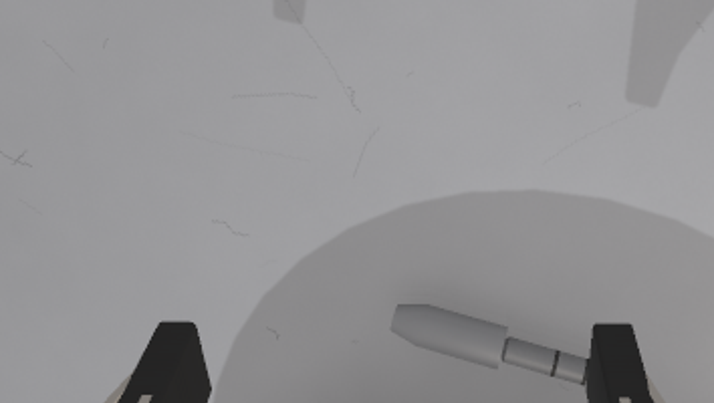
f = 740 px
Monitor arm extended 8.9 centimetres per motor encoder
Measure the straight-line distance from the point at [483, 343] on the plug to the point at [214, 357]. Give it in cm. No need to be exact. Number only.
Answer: 8
